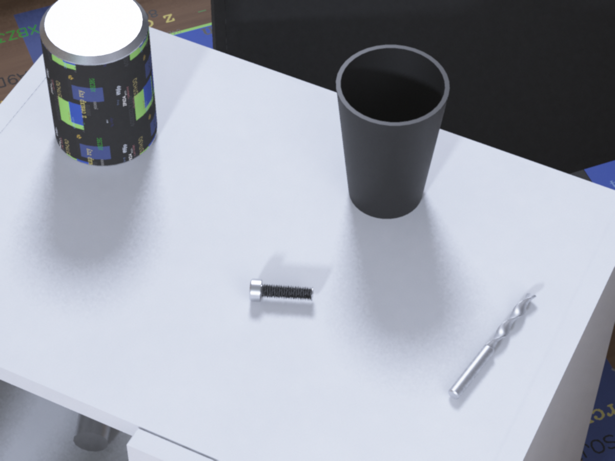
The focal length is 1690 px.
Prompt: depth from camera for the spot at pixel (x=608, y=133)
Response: Its depth is about 163.9 cm.

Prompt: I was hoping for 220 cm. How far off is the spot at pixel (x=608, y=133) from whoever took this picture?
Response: The camera is 163.9 cm from the spot at pixel (x=608, y=133).

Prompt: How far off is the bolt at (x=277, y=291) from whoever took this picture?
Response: Maybe 112.9 cm.

